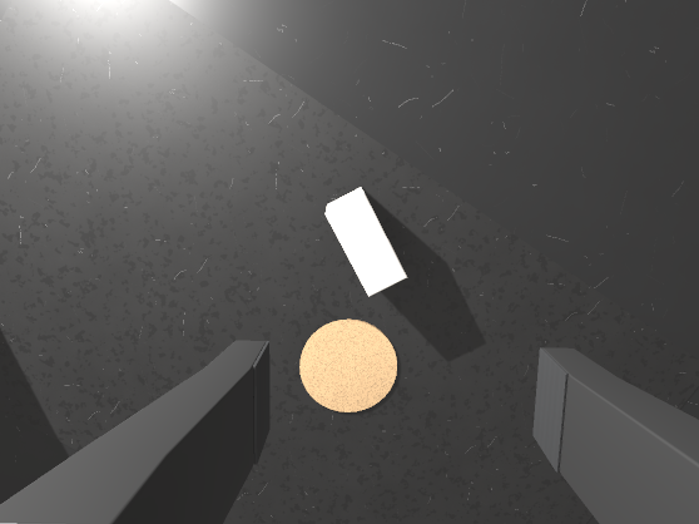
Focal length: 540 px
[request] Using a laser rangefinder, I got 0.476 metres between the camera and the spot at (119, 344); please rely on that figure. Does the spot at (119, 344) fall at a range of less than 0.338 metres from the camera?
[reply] no
